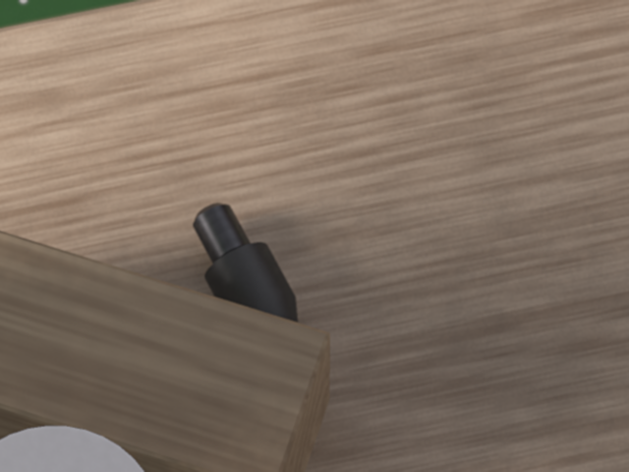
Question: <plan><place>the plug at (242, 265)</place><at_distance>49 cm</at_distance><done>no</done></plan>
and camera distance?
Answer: 60.7 cm

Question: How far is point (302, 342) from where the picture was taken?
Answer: 56.8 cm

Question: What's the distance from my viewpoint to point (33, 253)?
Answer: 57.6 cm

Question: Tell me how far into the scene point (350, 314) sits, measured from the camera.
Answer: 62 cm

